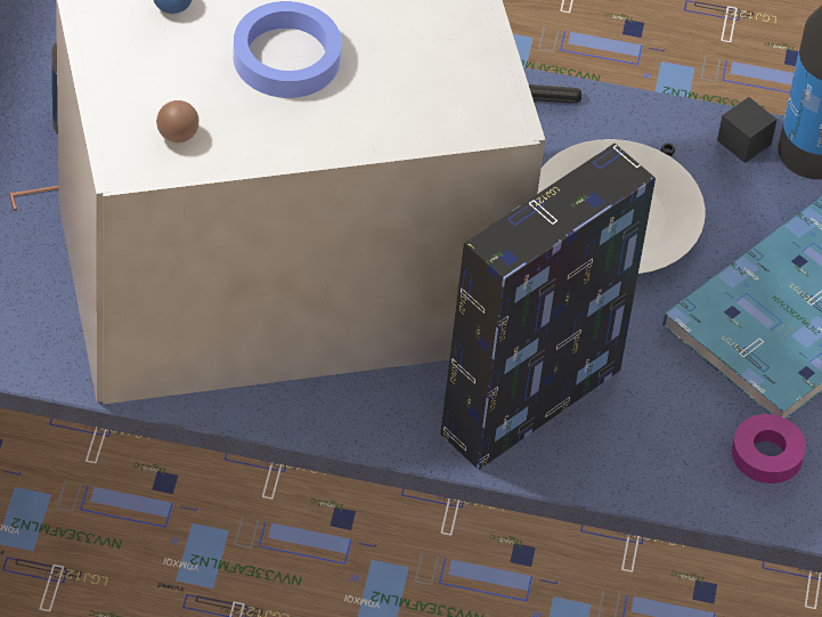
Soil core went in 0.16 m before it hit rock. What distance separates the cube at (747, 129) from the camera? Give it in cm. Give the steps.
True span ≈ 5.8 cm
Edge pixels: (725, 113), (767, 146)
Apparent span = √((767 - 725)² + (146 - 113)²) = 53 px
Focal length ≈ 3590 px
Depth = focal length · true span / apparent span = 3590 · 5.8 / 53 = 392.9 cm
